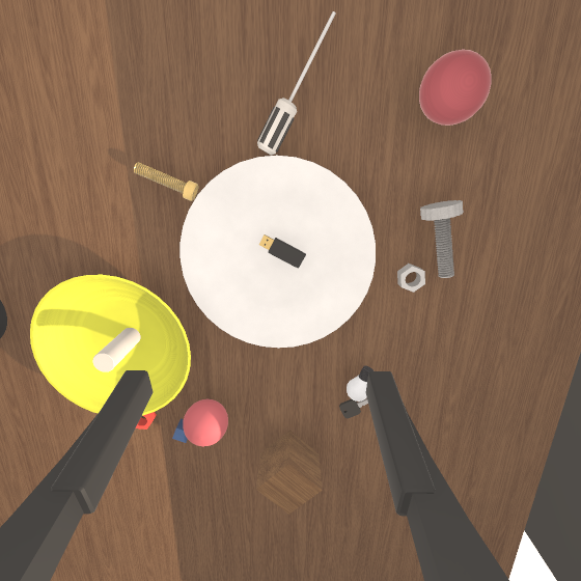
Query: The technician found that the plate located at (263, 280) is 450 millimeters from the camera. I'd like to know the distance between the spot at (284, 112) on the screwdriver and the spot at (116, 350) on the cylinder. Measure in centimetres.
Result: 34.3
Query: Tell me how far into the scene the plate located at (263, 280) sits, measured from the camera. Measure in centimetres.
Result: 45
